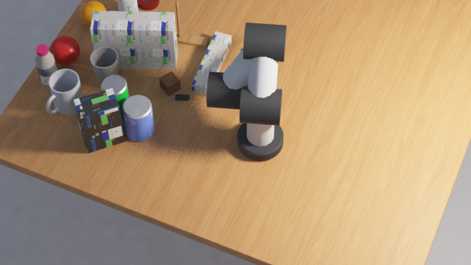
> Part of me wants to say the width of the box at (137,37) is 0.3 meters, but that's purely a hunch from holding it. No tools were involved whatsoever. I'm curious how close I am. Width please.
about 0.22 meters
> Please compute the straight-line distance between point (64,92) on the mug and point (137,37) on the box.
about 0.25 meters
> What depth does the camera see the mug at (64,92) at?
about 2.7 meters
